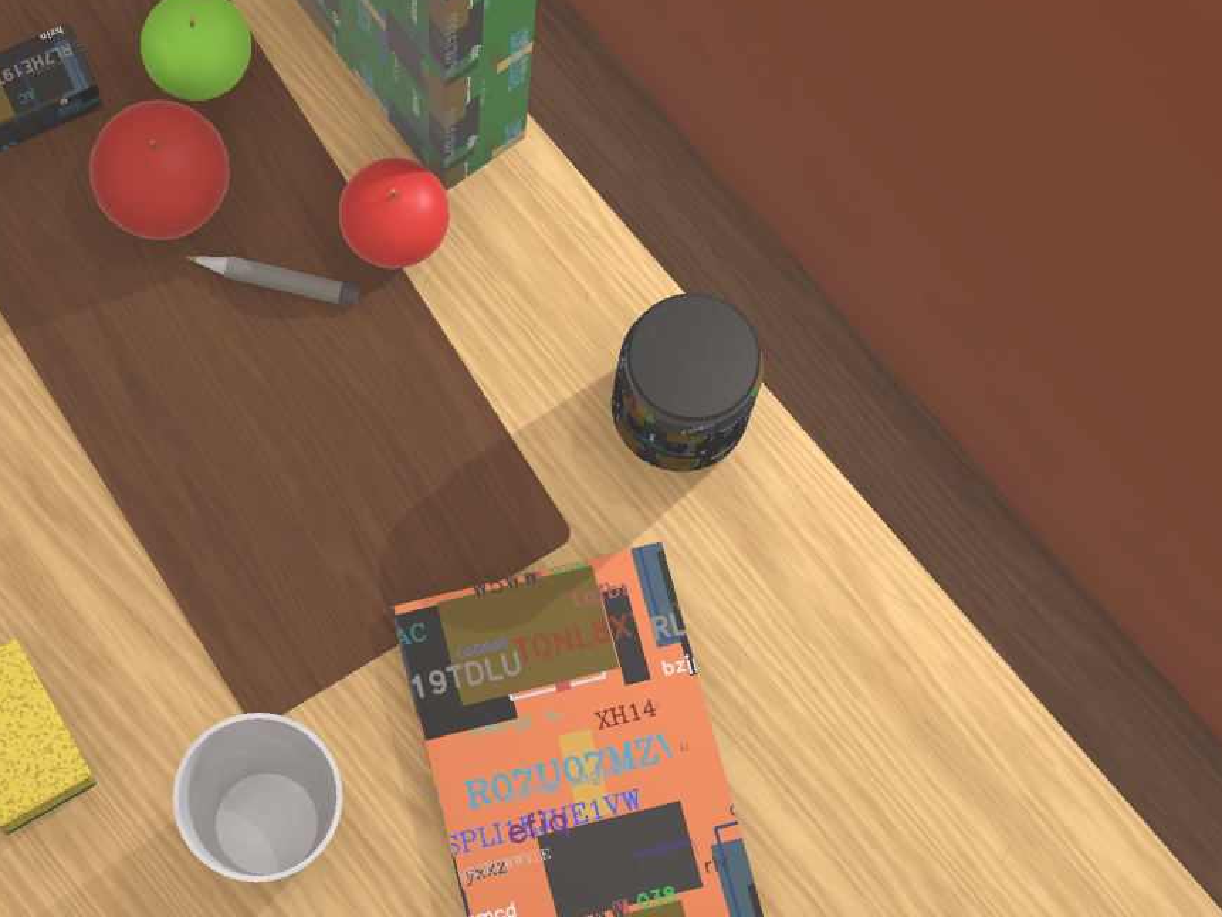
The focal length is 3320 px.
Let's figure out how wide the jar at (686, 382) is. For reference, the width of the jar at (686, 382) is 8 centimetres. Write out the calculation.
True size: about 8.0 cm (from the question)
There's nothing to calculate: the width is 8.0 cm.
